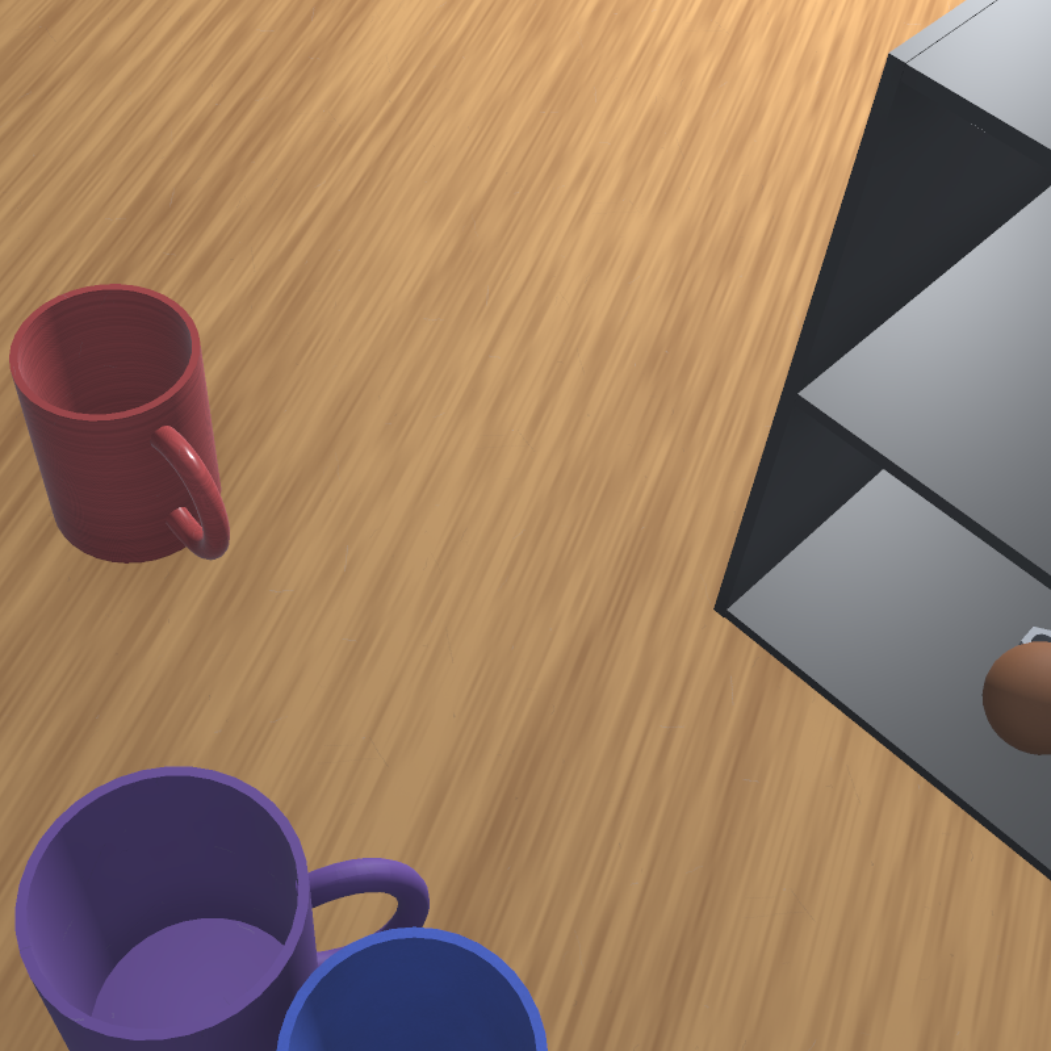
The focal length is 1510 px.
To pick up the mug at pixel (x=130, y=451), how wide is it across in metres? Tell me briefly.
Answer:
Edge to edge, the mug at pixel (x=130, y=451) spans 0.065 m.
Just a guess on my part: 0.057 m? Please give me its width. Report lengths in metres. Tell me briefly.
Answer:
The mug at pixel (x=130, y=451) measures 0.065 m across.
